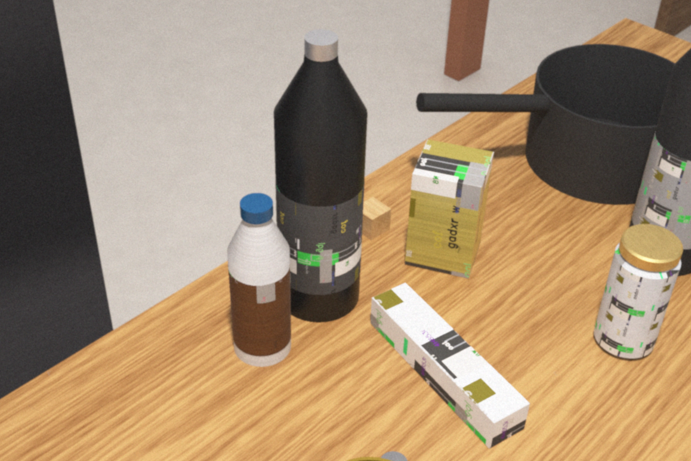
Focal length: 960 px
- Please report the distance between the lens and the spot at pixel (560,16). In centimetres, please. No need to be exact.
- 324 cm or so.
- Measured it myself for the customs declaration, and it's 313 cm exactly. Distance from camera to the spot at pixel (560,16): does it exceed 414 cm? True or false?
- False.
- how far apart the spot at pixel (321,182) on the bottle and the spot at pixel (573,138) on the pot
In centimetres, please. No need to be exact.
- 38 cm
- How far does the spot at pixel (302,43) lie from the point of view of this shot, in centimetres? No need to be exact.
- That's 295 cm.
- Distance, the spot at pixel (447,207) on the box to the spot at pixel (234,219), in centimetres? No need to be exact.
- Straight line: 134 cm.
